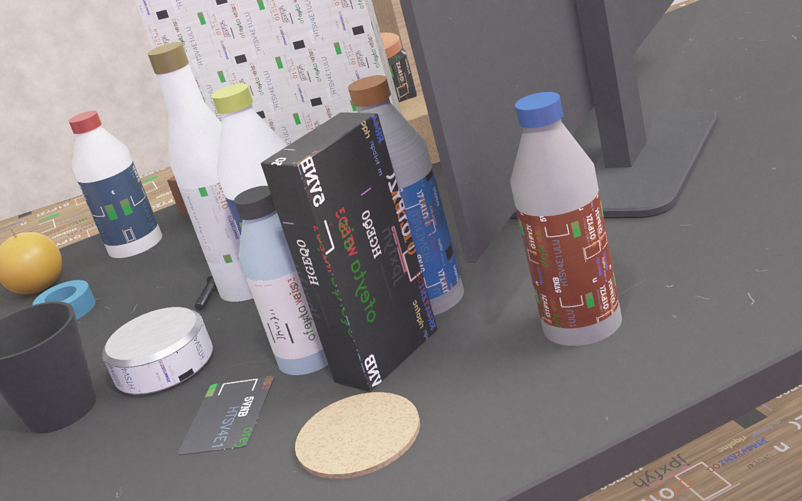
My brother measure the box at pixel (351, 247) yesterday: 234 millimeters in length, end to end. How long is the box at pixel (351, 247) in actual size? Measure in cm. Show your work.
True size = 23.4 cm (your figure)
So the length is 23.4 cm.
